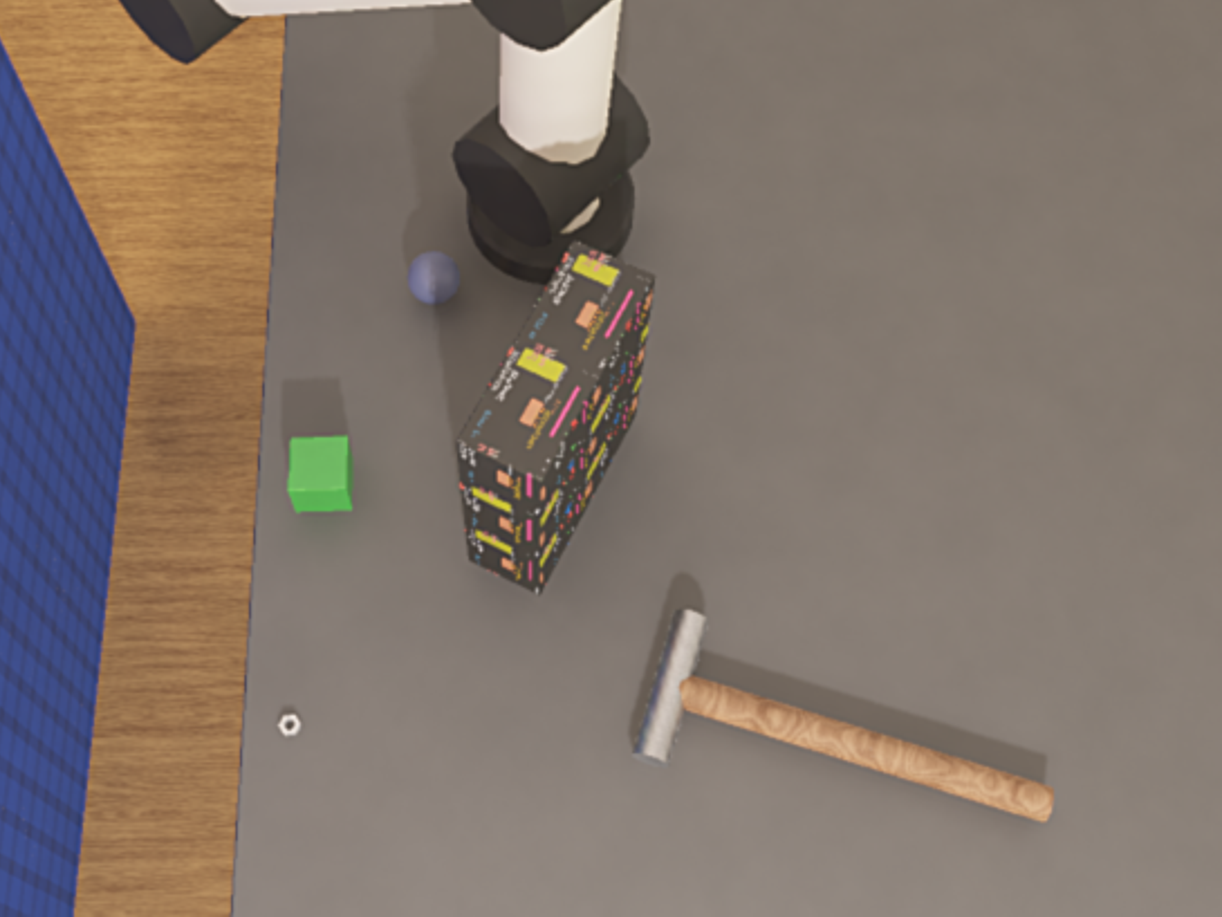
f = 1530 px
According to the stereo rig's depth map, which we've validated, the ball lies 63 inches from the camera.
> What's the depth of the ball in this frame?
63 inches.
